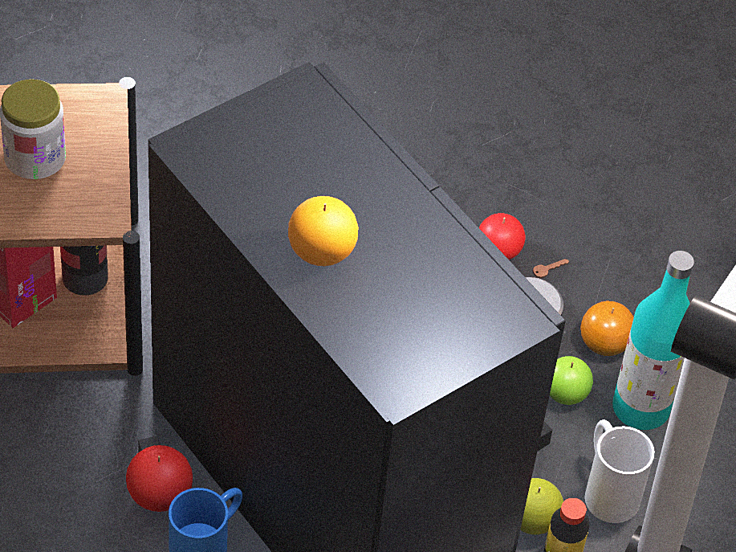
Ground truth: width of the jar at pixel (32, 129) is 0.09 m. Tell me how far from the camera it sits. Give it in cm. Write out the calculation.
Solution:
Real size = 9.0 cm (given)
Opposite edges: (1, 131), (63, 127)
Size in the image = sqrt((63 - 1)**2 + (131 - 127)**2) = 62 px
Focal length ~ 2320 px
Depth = focal length * real size / size in the image = 2320 * 9.0 / 62 = 336.8 cm
